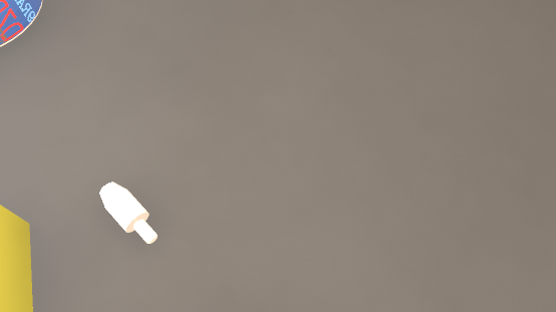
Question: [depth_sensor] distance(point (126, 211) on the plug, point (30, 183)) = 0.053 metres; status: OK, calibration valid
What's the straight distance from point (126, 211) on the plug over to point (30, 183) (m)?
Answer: From what you told me, 0.053 meters.

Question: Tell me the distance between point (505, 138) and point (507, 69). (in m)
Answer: I get 0.044 meters.

